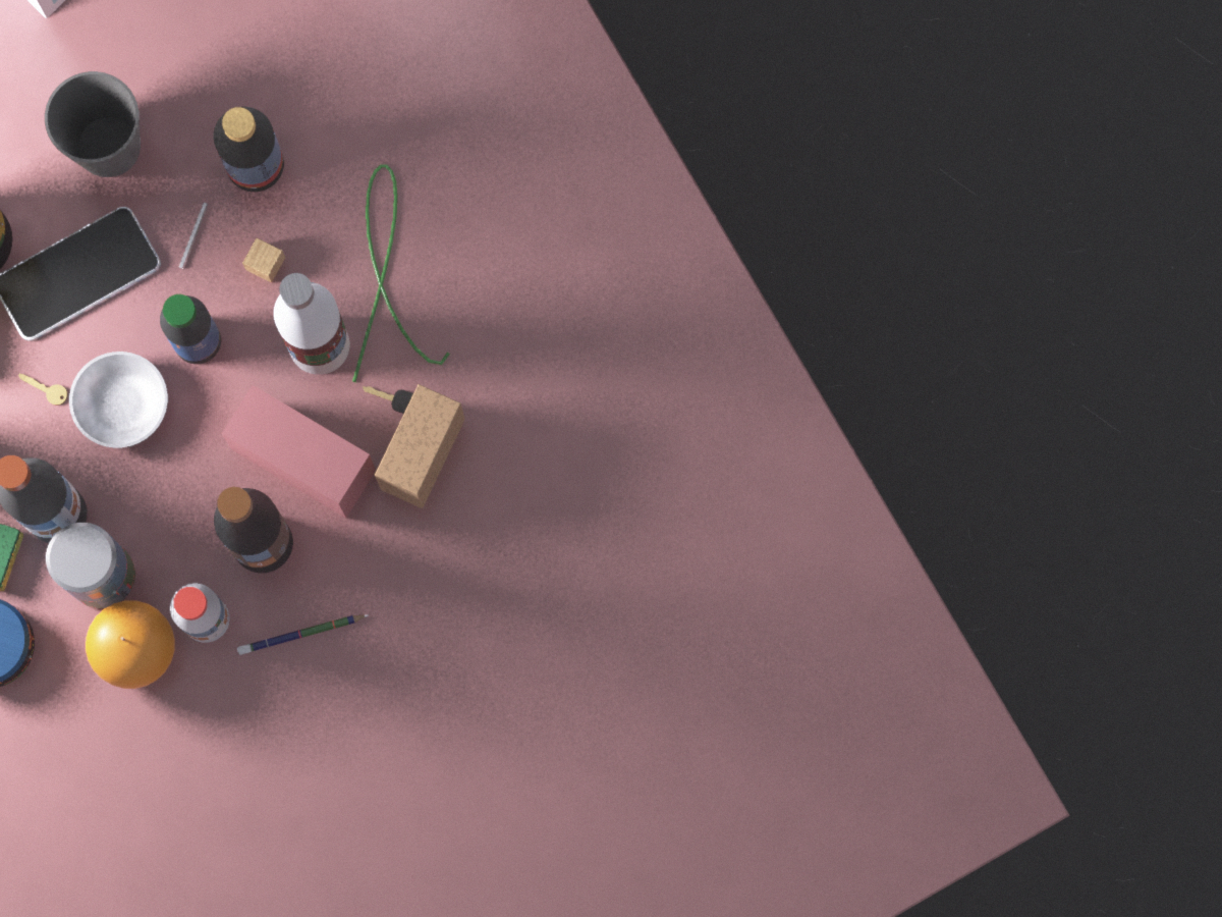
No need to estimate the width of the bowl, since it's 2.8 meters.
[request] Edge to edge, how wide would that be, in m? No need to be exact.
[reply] It looks closer to 0.1 meters, so I'd double-check that 2.8 meters.
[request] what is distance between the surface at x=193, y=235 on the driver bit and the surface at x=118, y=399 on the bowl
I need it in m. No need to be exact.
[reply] approximately 0.2 meters
